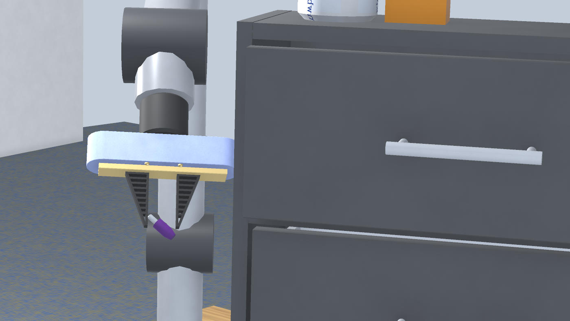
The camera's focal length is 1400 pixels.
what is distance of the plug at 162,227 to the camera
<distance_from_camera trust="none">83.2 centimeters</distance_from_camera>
The plug at 162,227 sits about 140 centimeters away.
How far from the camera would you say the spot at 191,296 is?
Looks like 187.4 centimeters.
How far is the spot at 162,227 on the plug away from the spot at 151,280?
My estimate is 325.5 centimeters.
